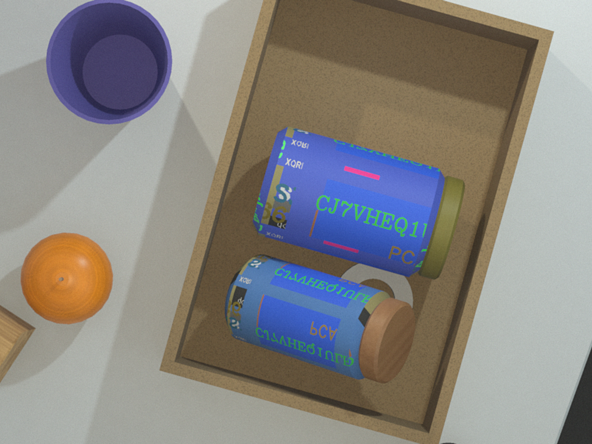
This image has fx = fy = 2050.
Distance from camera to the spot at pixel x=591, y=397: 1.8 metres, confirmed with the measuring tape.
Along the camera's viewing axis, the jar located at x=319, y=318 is 1.2 metres out.
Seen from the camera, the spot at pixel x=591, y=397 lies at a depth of 1.8 metres.
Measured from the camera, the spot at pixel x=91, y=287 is 1.2 metres away.
